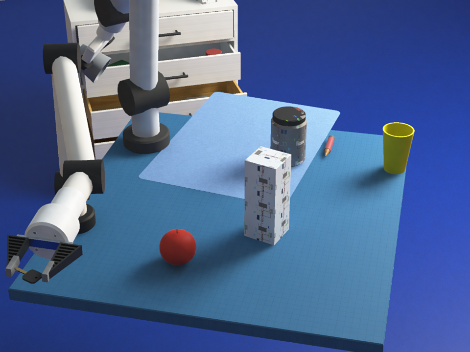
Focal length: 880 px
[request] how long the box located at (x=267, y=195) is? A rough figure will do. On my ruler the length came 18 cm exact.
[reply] 18 cm
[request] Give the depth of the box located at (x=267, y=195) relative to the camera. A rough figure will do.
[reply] 160 cm
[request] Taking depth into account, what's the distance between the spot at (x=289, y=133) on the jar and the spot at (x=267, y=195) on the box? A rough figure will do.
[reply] 28 cm
